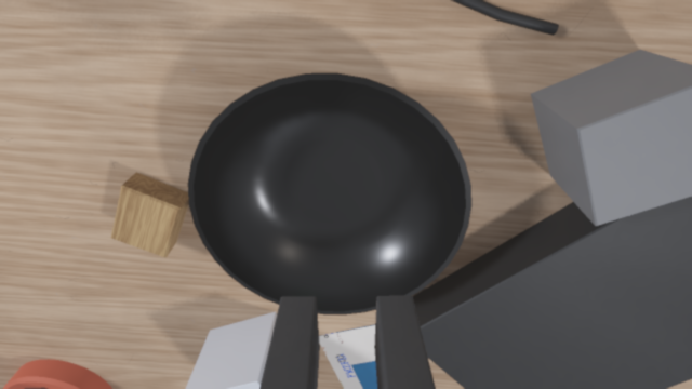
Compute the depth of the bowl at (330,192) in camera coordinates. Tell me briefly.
Maybe 9.6 inches.
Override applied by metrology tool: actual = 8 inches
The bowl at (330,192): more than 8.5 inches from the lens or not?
no
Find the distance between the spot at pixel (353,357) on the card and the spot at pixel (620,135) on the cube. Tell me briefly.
I get 8.3 inches.
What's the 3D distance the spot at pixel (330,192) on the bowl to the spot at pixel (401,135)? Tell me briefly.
1.9 inches
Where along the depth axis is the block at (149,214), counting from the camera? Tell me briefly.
The depth is 7.8 inches.
